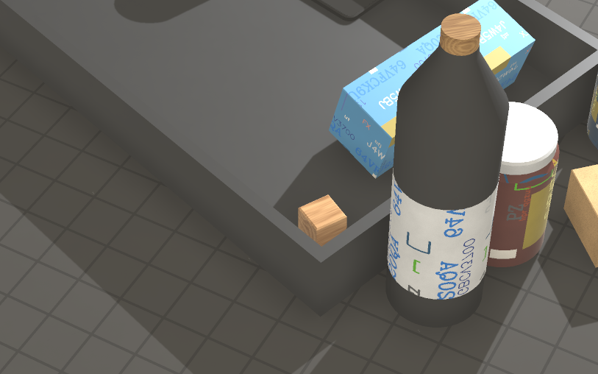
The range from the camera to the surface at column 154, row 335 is 1245mm.
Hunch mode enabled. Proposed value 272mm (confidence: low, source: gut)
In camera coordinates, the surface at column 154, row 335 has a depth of 1245mm.
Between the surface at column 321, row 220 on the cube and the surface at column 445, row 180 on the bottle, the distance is 205mm.
